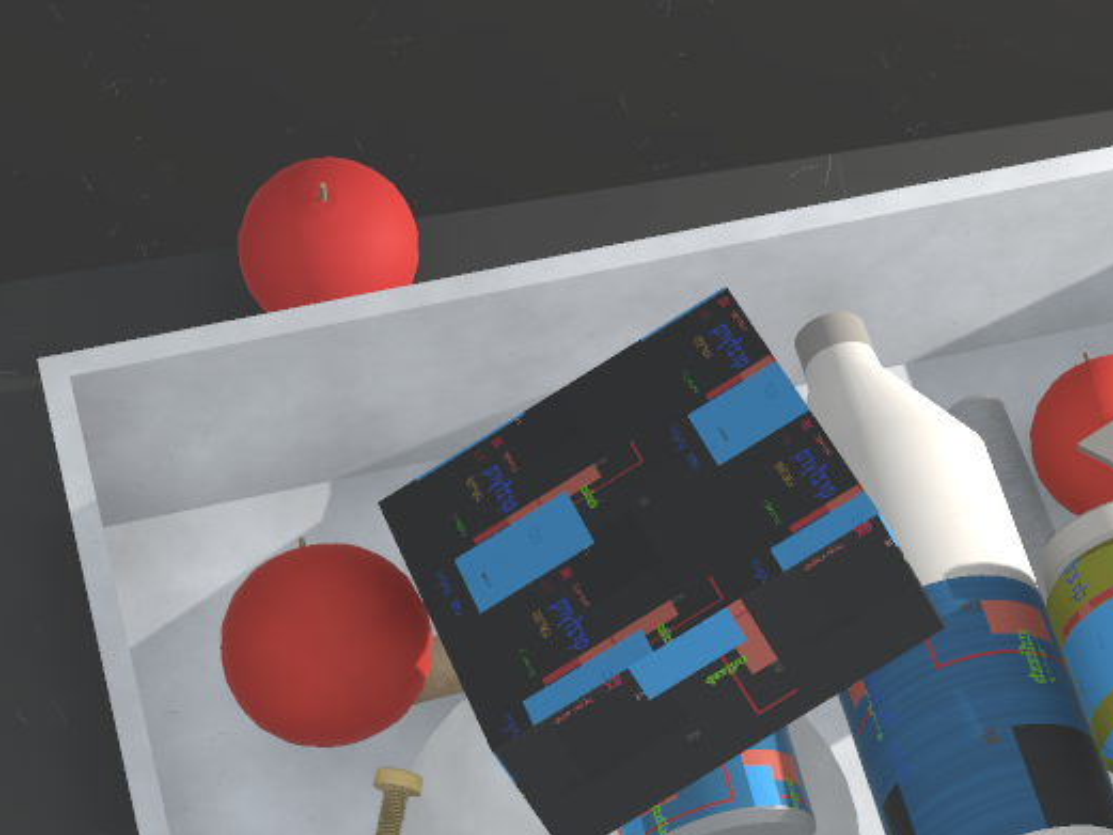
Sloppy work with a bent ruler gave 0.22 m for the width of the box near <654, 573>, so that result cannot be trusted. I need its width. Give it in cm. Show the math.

Depth ≈ 135.9 cm
Edge pixels: (462, 686), (838, 455)
Span in pixels = √((838 − 462)² + (686 − 455)²) = 441 px
Focal length ≈ 3810 px
Physical span = depth × span in pixels ÷ focal length = 135.9 × 441 ÷ 3810 = 15.7 cm
